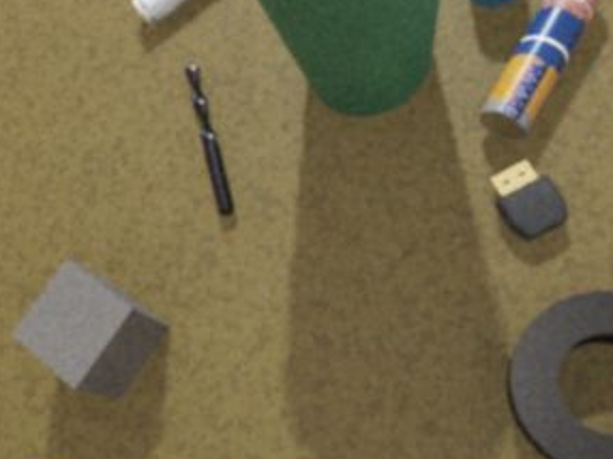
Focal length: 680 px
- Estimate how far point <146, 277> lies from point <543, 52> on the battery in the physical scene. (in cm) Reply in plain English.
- My estimate is 17.9 cm.
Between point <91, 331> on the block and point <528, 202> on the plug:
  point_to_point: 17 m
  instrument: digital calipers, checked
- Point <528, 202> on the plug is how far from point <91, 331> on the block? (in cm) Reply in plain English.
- About 16.7 cm, going by the photo. Is 17 m a typo?
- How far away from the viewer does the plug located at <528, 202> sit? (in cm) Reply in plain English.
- Depth: 25.8 cm.
